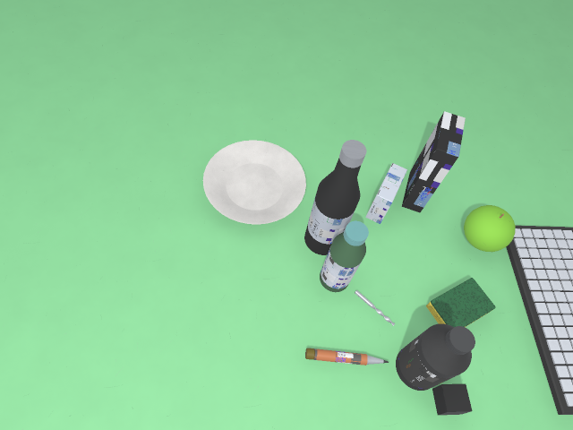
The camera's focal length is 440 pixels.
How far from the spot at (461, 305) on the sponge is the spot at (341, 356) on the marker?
20.4 centimetres

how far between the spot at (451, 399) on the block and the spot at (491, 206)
31.3 centimetres

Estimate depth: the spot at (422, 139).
86.5 centimetres

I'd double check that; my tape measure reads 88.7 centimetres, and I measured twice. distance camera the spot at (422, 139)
88.7 centimetres

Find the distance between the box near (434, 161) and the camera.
67.9 centimetres

